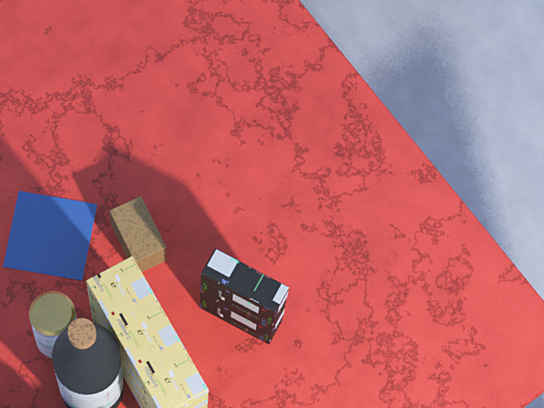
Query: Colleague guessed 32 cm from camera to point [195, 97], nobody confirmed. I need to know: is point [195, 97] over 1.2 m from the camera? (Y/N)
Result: Y.
